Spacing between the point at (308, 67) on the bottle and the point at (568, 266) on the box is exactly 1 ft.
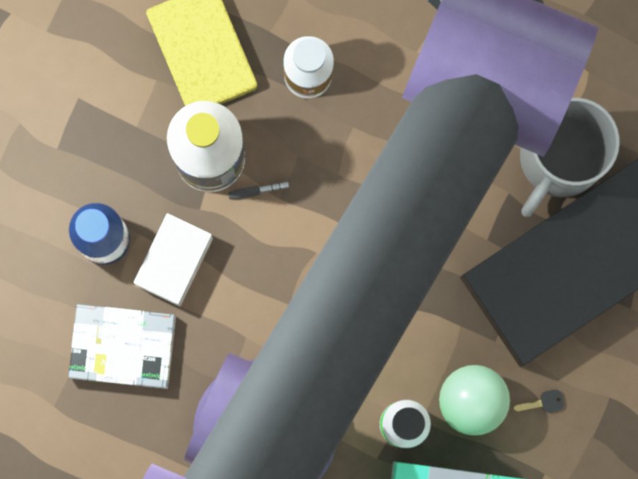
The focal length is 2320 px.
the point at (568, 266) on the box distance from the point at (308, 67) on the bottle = 1 ft
